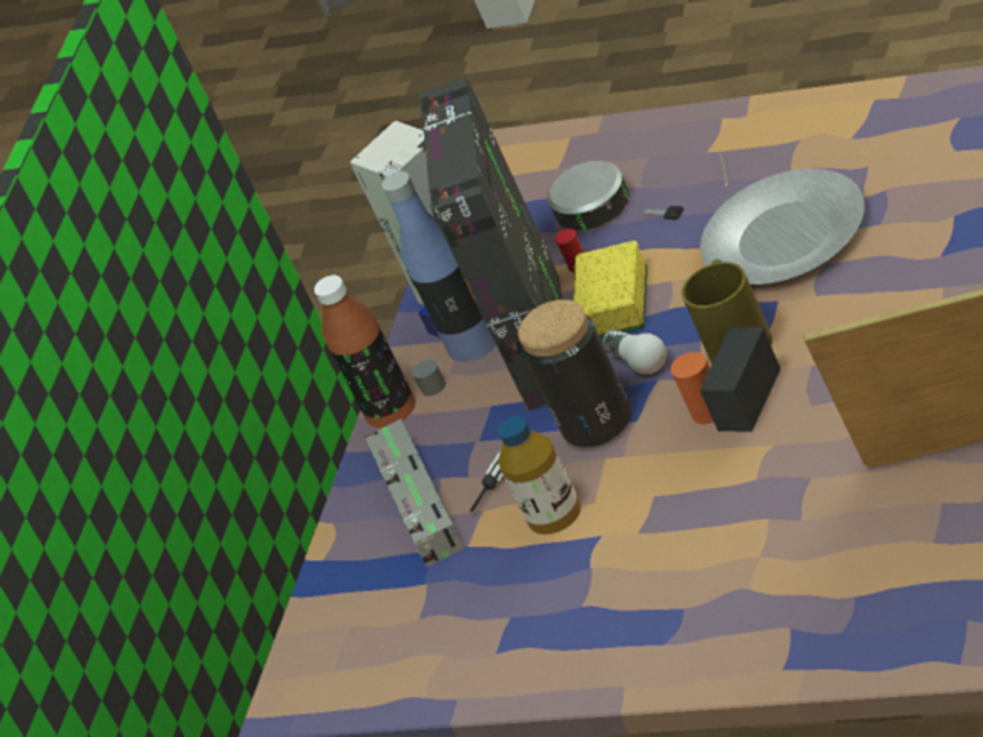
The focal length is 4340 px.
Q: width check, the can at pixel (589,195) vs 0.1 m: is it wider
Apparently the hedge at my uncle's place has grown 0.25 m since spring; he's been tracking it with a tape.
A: no
